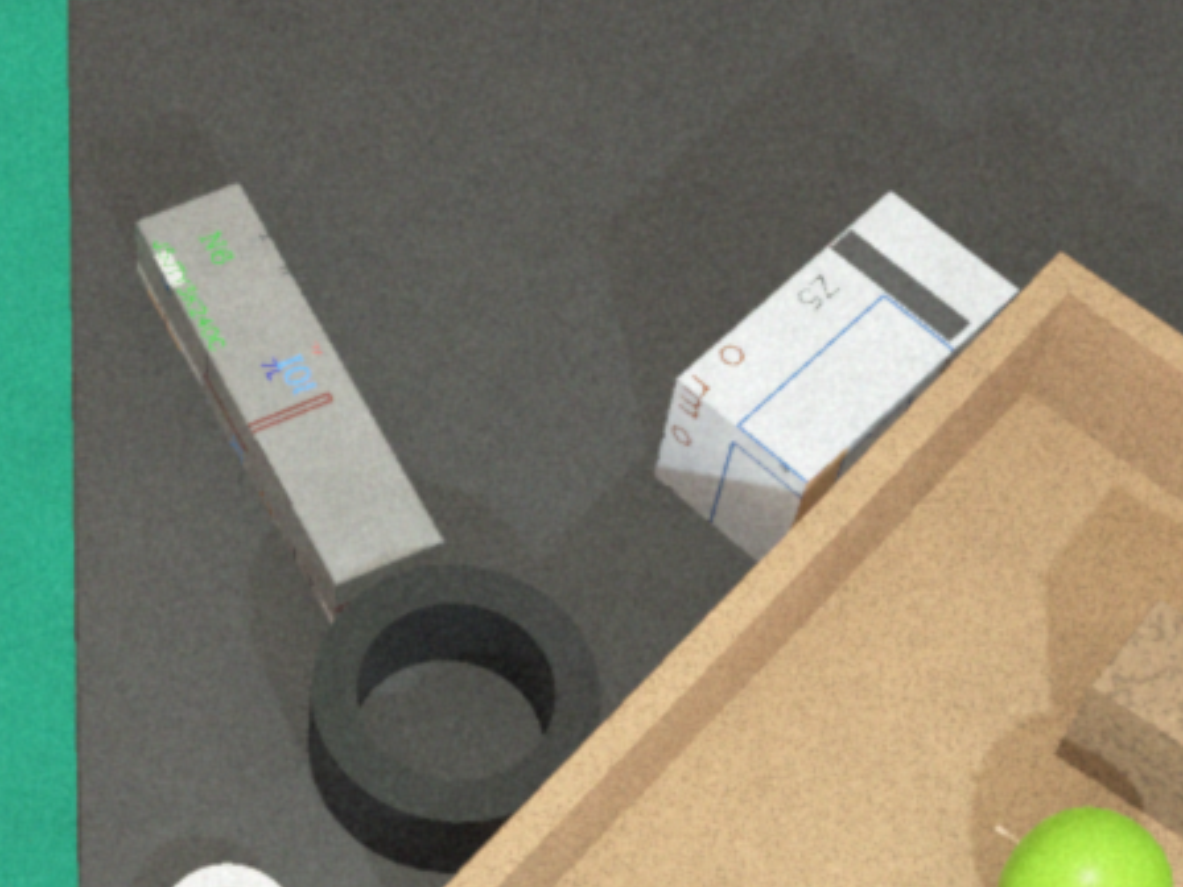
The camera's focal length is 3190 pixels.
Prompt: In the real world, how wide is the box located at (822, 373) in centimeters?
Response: ~7 cm

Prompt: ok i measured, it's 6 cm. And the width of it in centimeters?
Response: 6 cm

